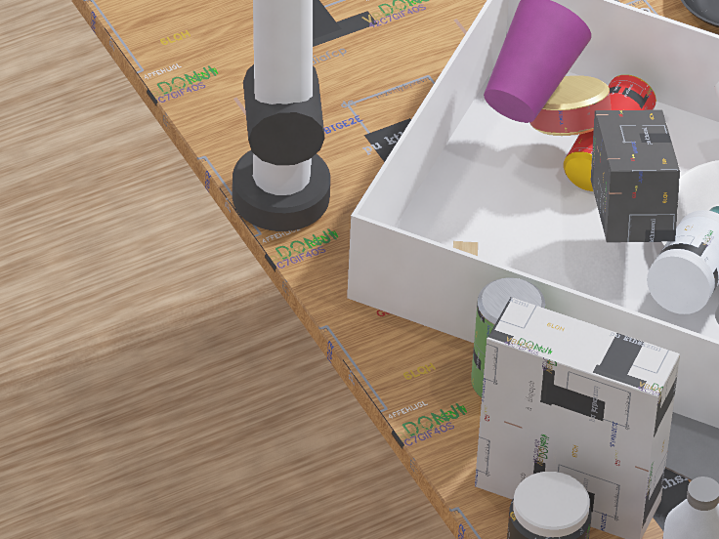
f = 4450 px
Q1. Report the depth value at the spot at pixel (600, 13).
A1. 4.62 meters

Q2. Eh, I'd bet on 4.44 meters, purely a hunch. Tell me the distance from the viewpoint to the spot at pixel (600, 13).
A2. 4.62 meters

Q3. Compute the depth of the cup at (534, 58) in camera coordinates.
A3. 4.49 meters

